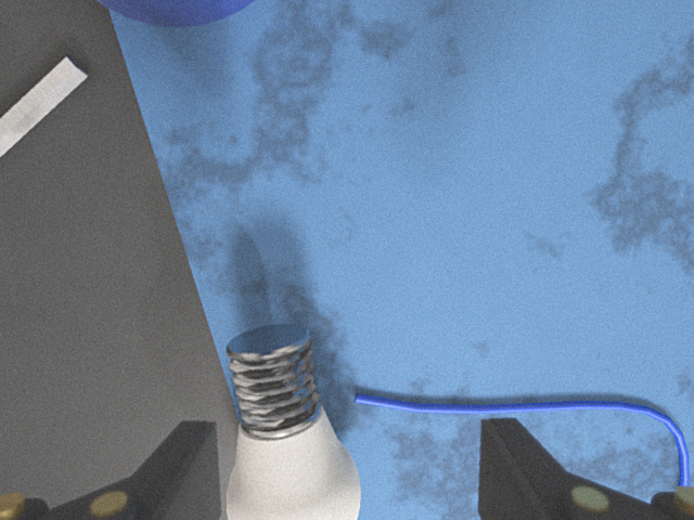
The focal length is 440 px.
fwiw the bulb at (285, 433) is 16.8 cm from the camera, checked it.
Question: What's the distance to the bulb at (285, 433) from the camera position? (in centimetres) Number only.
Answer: 16.8

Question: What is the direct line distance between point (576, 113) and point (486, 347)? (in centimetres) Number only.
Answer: 11.3

